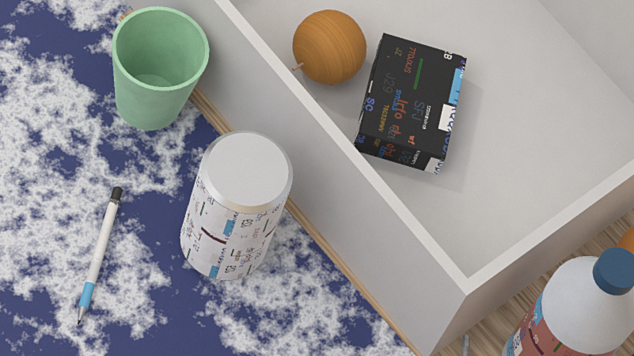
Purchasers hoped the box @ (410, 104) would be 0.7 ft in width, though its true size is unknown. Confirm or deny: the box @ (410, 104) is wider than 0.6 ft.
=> No
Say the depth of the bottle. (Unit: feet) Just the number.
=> 4.4
